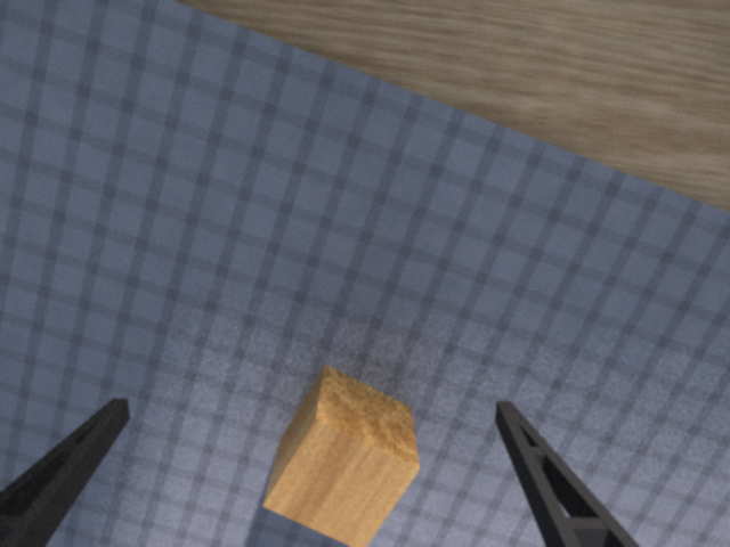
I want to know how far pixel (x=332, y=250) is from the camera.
about 225 millimetres
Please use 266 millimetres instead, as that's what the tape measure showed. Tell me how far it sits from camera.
266 millimetres
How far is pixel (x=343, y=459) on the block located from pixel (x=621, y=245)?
about 165 millimetres
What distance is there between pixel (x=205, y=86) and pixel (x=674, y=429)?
about 294 millimetres
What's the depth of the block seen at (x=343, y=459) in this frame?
about 240 millimetres
